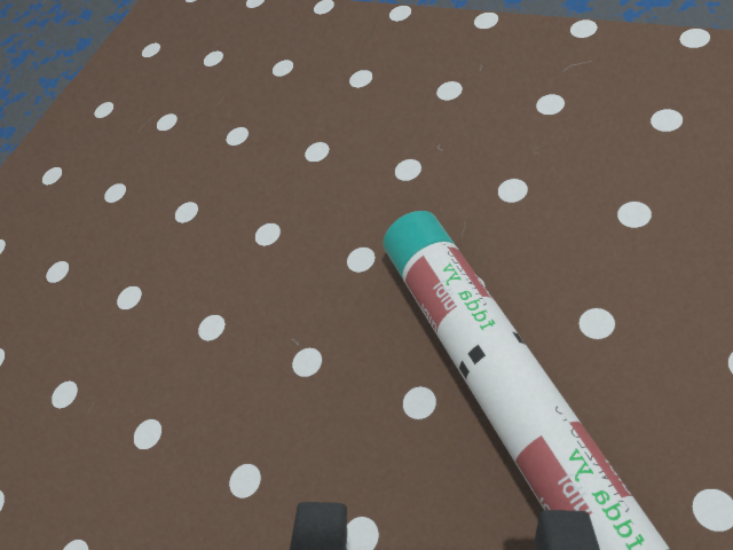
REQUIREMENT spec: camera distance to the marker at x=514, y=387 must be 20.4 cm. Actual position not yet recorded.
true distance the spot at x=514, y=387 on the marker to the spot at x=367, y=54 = 15.7 cm
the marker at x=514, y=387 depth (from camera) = 15.5 cm
